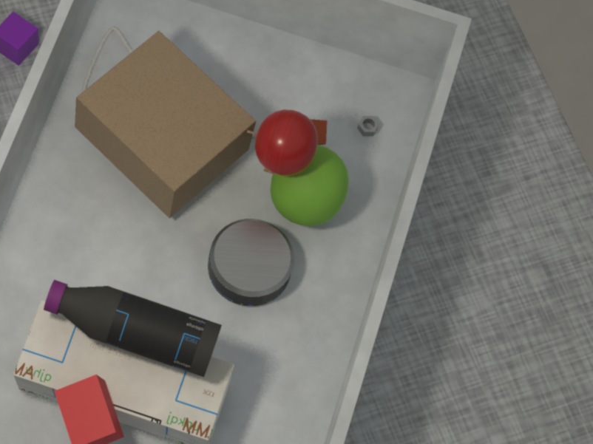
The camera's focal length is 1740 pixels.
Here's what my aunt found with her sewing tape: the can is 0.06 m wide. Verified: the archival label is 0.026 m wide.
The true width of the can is 0.06 m.
